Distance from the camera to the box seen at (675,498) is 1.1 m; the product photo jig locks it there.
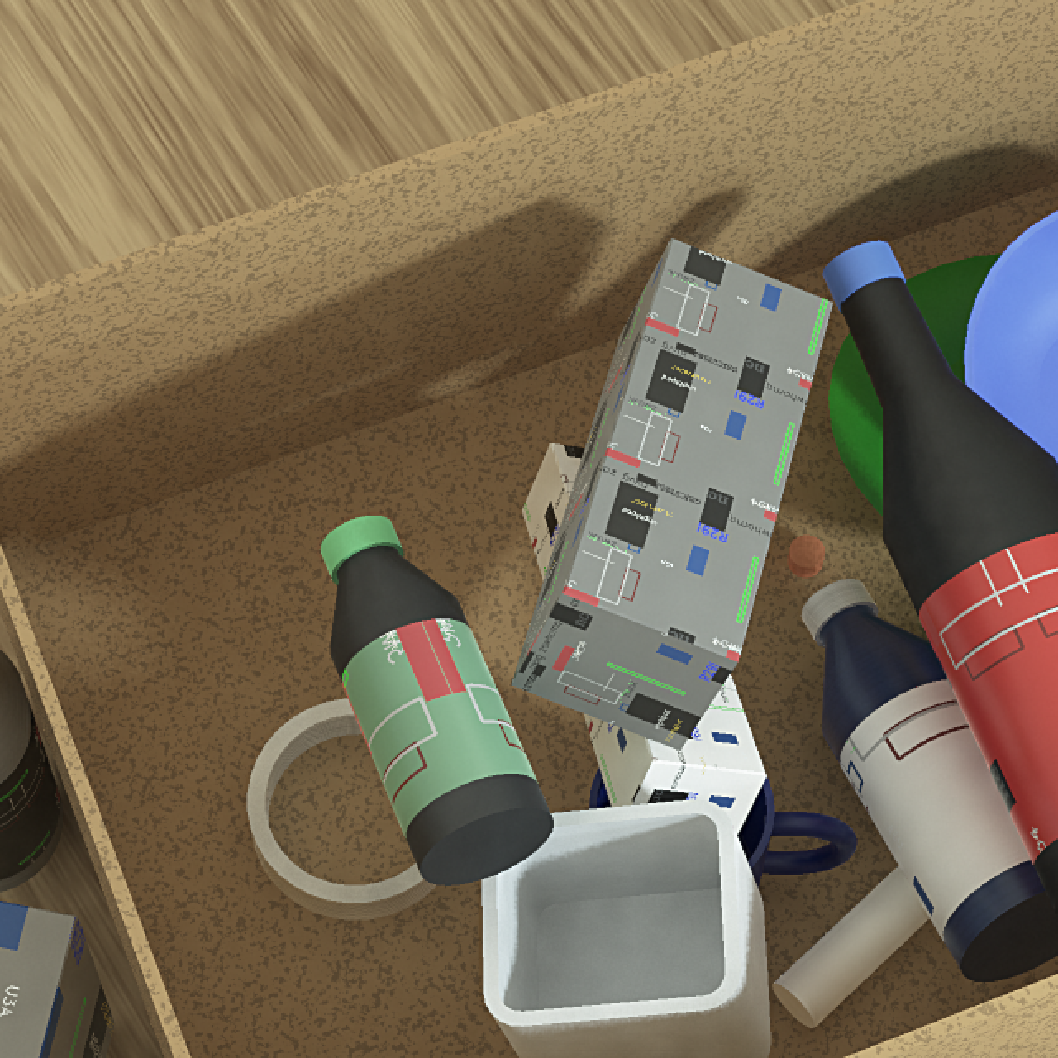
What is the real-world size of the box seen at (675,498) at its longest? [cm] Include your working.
Depth = 110.0 cm (your figure)
Edges: (609, 722), (750, 269)
Apparent size = sqrt((750 - 609)^2 + (722 - 269)^2) = 474 px
Focal length ≈ 3560 px
Actual size = depth * apparent size / focal length = 110.0 * 474 / 3560 = 14.6 cm
